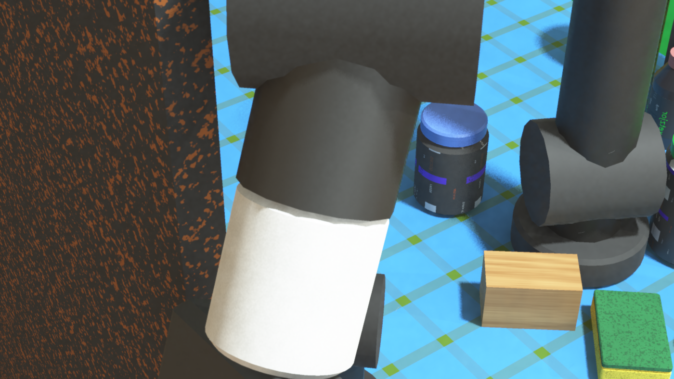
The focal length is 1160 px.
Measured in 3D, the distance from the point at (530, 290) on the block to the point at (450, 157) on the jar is 0.16 meters.
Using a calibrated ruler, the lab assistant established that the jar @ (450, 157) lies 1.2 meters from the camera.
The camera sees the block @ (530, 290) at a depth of 1.1 meters.
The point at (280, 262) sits 0.4 meters from the camera.
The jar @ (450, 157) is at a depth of 1.2 meters.
